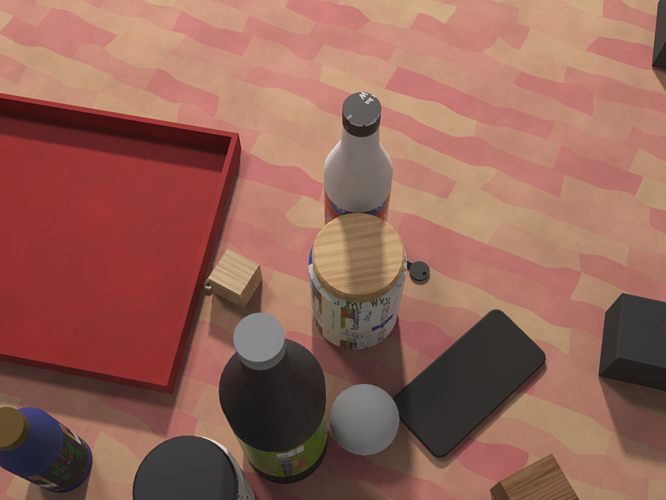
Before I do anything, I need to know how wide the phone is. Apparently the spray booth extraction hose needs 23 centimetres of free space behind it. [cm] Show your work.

Depth ~ 77.4 cm
Edges: (442, 354), (494, 409)
Size in pixels = sqrt((494 - 442)**2 + (409 - 354)**2) = 76 px
Focal length ~ 830 px
Physical size = depth * size in pixels / focal length = 77.4 * 76 / 830 = 7.1 cm
